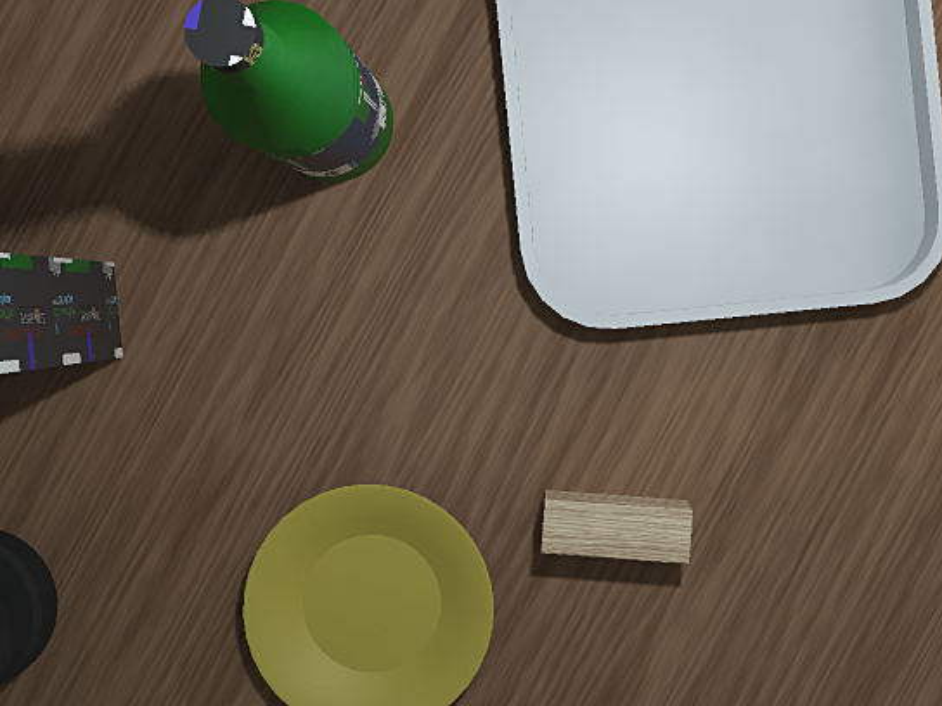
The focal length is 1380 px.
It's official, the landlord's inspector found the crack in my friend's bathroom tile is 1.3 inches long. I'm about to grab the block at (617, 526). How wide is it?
1.5 inches
